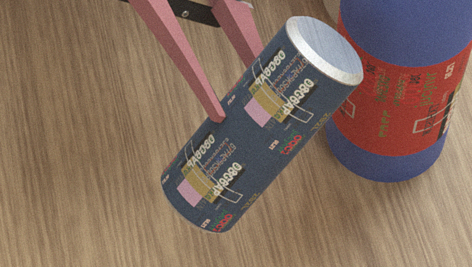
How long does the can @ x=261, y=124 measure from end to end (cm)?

14

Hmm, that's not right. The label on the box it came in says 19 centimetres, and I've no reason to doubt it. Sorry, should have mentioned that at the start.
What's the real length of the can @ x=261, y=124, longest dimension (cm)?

19

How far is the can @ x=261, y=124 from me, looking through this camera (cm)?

96

